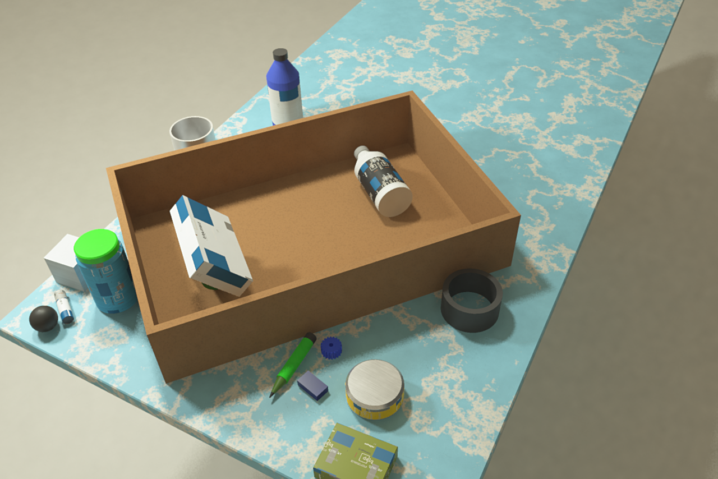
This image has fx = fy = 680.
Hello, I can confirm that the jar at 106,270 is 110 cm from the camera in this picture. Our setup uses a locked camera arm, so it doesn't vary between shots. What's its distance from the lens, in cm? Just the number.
110
